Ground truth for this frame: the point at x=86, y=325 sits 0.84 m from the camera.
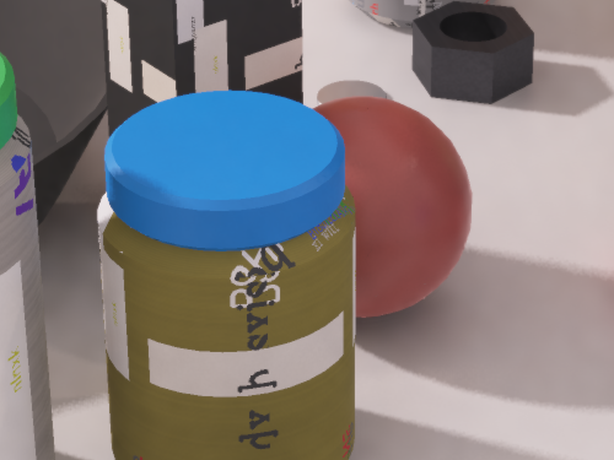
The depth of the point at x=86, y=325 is 0.84 m.
